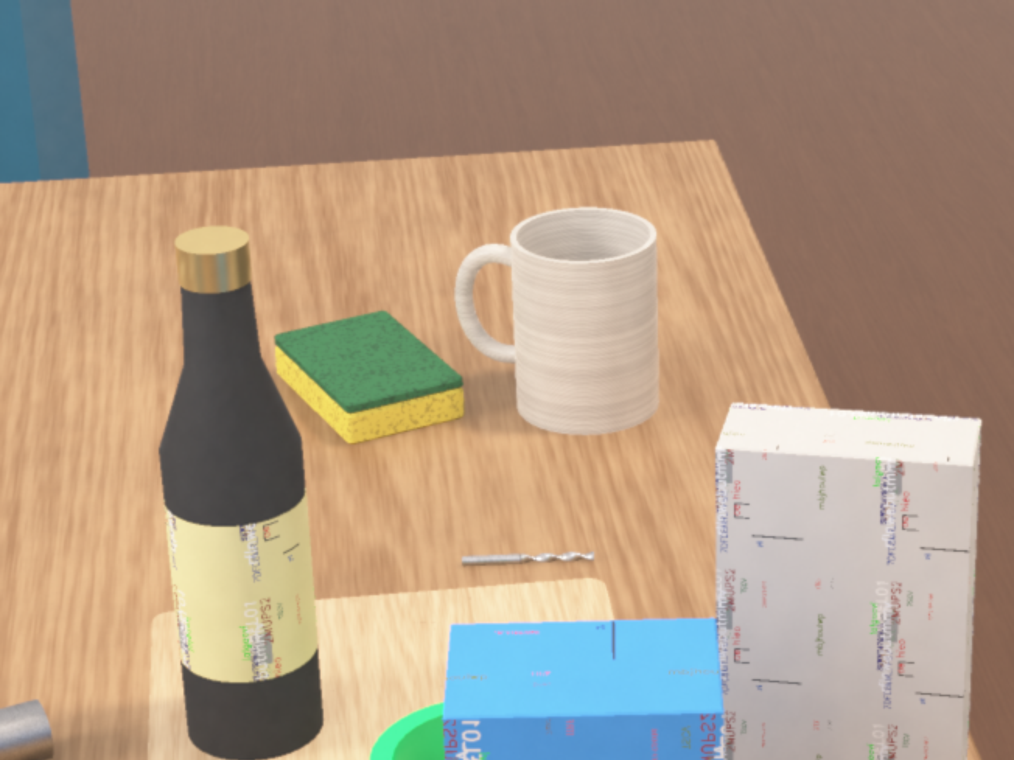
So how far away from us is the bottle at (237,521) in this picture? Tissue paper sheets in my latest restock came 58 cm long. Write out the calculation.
True size ≈ 23.5 cm
Endpoints: (209, 228), (260, 758)
Size in pixels = √((260 − 209)² + (758 − 228)²) = 532 px
Focal length ≈ 2880 px
Distance = focal length × true size ÷ size in pixels = 2880 × 23.5 ÷ 532 = 127.2 cm
